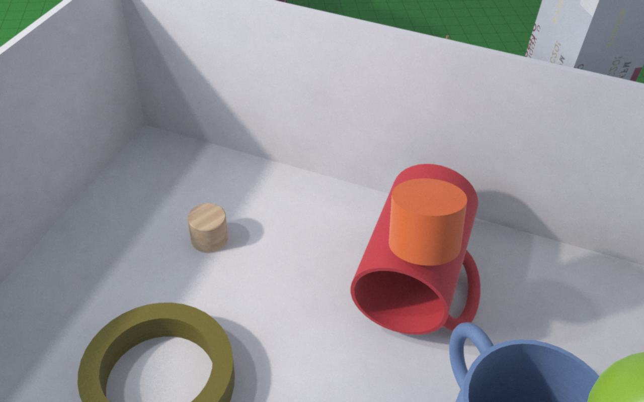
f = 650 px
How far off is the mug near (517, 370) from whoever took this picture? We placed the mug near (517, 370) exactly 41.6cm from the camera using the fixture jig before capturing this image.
41.6cm
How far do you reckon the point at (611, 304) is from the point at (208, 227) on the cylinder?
33.3cm
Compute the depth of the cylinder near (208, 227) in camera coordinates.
52.8cm
